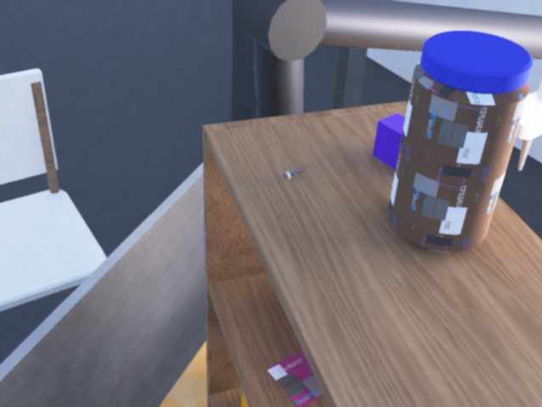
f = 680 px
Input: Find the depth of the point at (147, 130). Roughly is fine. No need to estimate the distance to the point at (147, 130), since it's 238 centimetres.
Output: 238 centimetres.
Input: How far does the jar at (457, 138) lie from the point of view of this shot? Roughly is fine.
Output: Depth: 32 centimetres.
